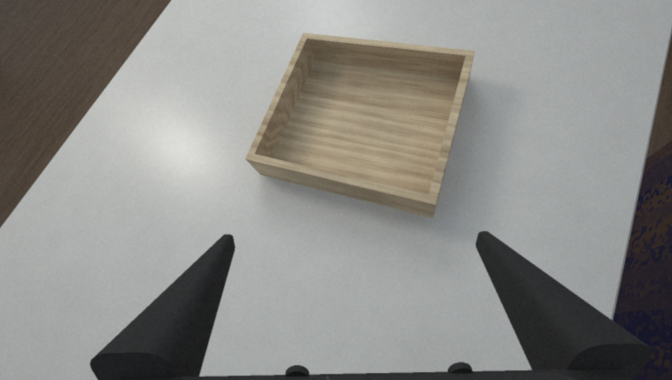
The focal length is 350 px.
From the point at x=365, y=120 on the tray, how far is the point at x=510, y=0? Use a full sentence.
A string stretched from the point at x=365, y=120 on the tray to the point at x=510, y=0 would measure 20.9 centimetres.
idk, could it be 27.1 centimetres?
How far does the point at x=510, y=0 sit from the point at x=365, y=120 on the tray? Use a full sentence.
The segment joining the point at x=365, y=120 on the tray and the point at x=510, y=0 has a length of 20.9 centimetres.
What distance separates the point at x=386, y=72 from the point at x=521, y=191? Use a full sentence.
In the real scene, the point at x=386, y=72 and the point at x=521, y=191 are separated by 17.9 centimetres, point to point.
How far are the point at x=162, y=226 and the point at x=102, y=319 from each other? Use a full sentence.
The distance from the point at x=162, y=226 to the point at x=102, y=319 is 10 centimetres.
